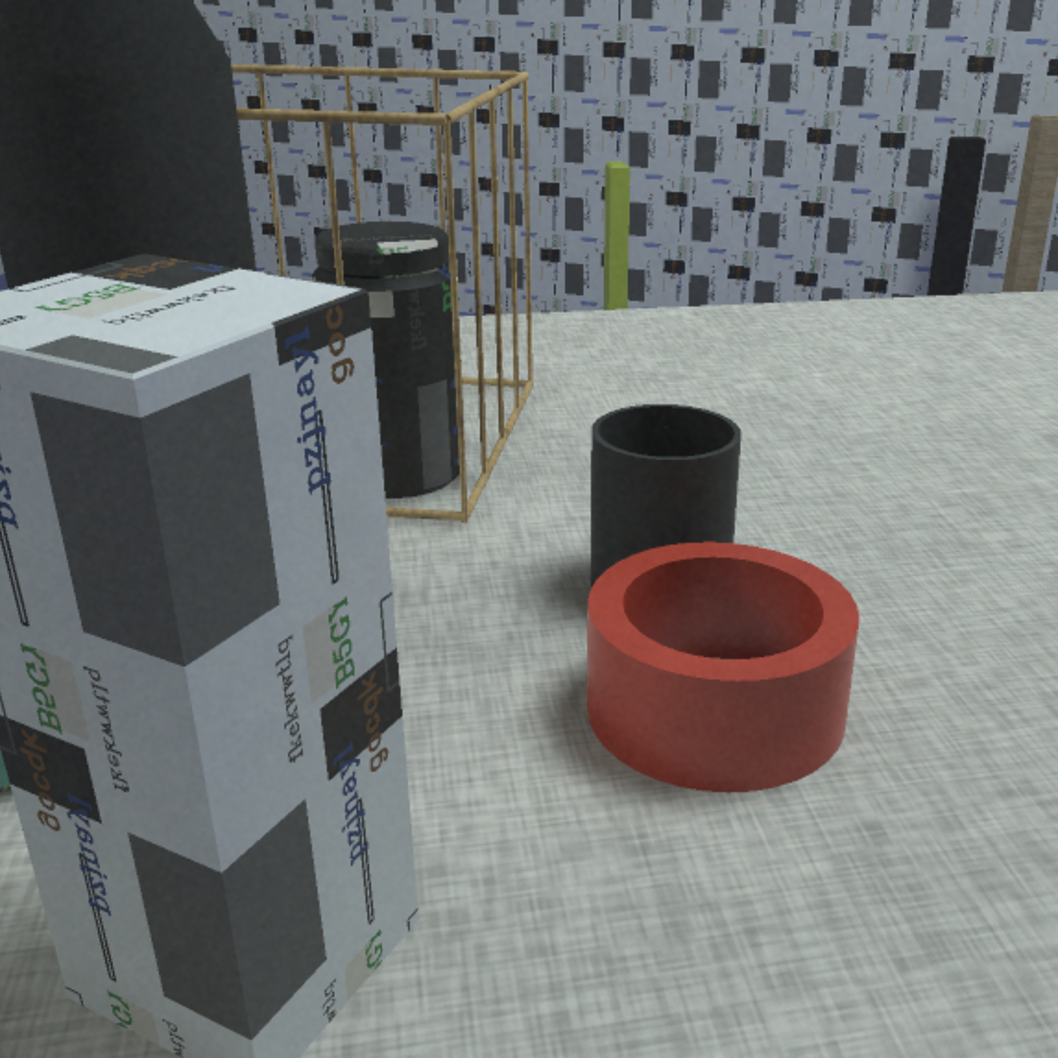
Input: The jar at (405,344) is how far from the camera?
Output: That's 58.6 cm.
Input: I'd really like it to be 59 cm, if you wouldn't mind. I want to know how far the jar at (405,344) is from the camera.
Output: It's 58.6 cm away.
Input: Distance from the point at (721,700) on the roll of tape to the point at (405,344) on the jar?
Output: Approximately 28.3 cm.
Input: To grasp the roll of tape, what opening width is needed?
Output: The roll of tape: about 9.6 cm.
